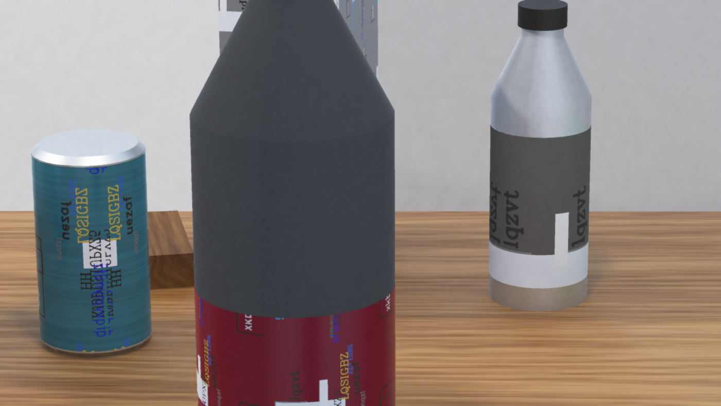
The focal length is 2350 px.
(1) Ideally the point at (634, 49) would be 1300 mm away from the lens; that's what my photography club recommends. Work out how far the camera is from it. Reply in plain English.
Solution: 4334 mm, roughly.
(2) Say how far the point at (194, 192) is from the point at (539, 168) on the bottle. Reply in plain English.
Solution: That's roughly 447 mm.
